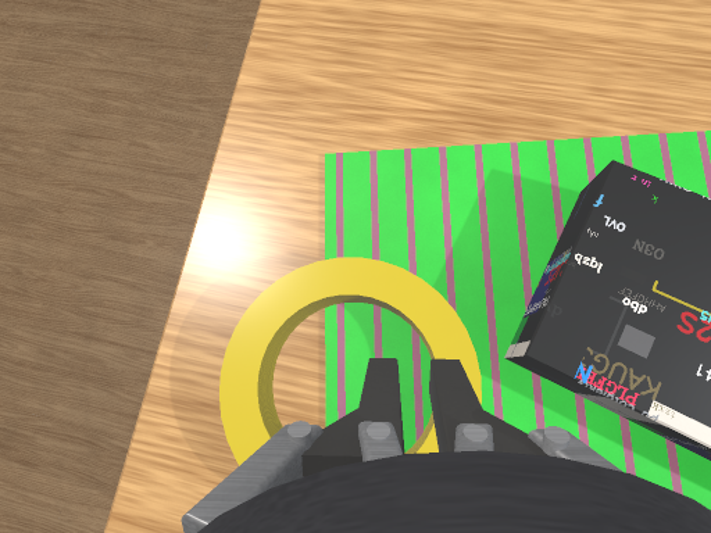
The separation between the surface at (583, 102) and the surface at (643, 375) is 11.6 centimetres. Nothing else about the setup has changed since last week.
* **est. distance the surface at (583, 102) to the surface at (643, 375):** 11.6 centimetres
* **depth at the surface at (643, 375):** 14.2 centimetres
